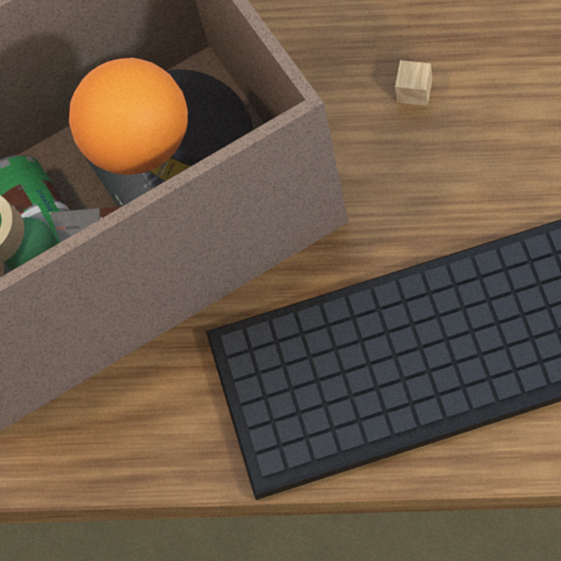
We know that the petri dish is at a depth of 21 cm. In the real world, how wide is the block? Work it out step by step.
Distance ≈ 130.3 cm
Edges: (396, 81), (431, 84)
Span in the image = √((431 - 396)² + (84 - 81)²) = 35 px
Focal length ≈ 1730 px
Actual span = distance · span in the image / focal length = 130.3 · 35 / 1730 = 2.6 cm
